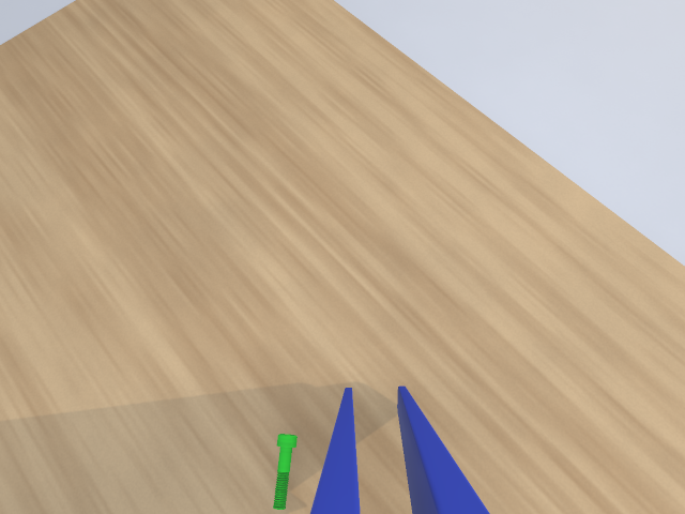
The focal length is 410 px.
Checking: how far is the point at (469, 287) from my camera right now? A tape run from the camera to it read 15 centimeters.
15 centimeters.
